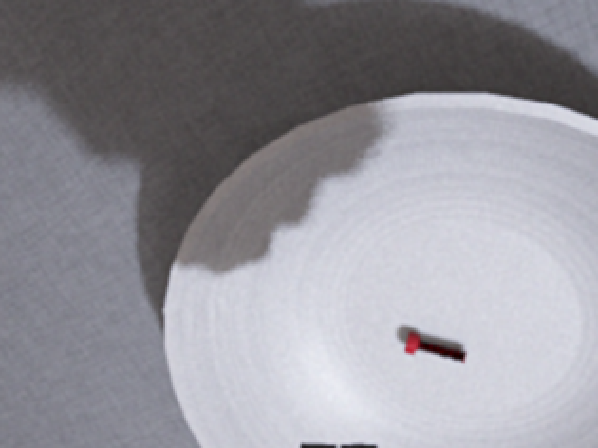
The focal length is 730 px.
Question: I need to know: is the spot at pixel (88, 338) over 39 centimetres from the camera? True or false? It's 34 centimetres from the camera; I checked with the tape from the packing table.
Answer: false

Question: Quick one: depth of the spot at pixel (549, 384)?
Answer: 27.2 centimetres

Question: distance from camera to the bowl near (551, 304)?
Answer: 25.9 centimetres

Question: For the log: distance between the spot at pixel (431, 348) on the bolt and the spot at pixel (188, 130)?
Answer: 12.2 centimetres

